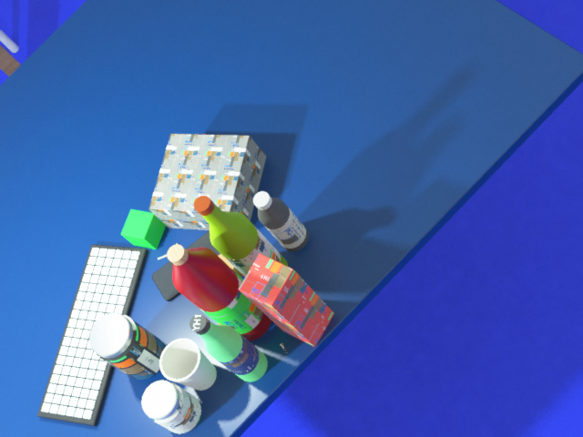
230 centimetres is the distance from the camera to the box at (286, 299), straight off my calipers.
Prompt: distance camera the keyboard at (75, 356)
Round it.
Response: That's 269 centimetres.

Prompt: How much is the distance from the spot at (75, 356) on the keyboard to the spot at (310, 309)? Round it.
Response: It comes to 67 centimetres.

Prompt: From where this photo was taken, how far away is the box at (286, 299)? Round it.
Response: The camera is 230 centimetres from the box at (286, 299).

